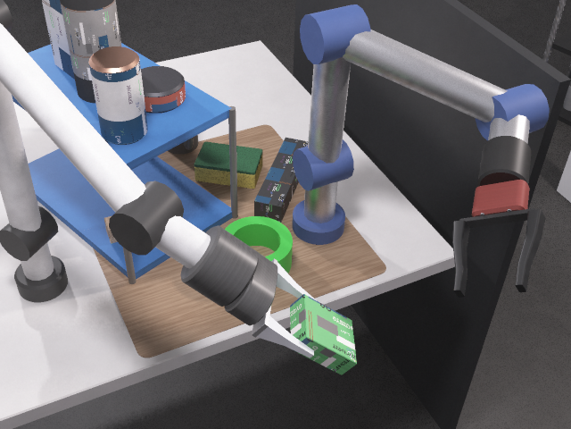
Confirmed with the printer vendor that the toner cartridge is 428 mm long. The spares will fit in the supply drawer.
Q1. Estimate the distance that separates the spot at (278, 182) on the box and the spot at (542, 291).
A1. 1024 mm

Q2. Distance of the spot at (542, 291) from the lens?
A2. 1958 mm

